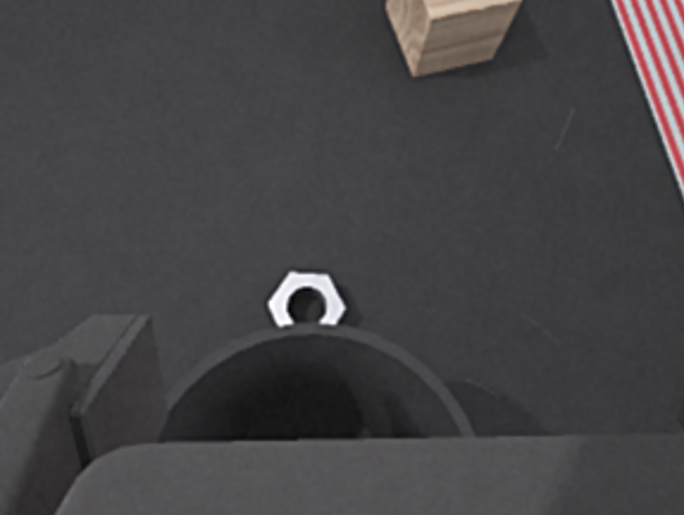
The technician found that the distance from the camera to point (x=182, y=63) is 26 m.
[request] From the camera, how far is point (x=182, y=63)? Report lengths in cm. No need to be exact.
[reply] 26 m can't be right. It looks like about 26 cm.
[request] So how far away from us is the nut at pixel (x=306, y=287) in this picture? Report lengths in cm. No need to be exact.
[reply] about 22 cm
